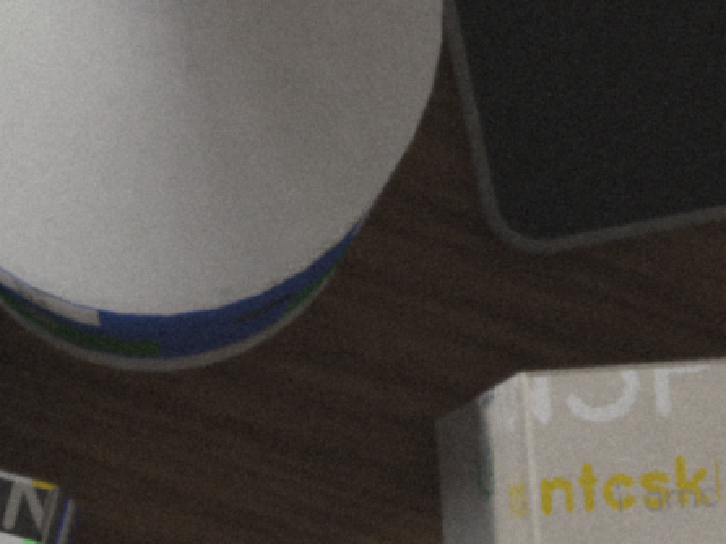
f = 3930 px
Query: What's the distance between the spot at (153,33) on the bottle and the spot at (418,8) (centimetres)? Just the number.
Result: 8.1
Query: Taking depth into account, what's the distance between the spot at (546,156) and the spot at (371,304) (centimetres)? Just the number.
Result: 4.1
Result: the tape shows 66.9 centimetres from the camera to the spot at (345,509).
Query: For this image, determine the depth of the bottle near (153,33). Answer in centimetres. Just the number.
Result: 41.5
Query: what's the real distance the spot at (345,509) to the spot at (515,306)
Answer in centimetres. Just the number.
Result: 4.5
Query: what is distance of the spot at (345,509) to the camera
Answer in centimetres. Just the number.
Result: 66.9
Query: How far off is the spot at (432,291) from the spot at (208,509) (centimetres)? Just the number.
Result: 5.3
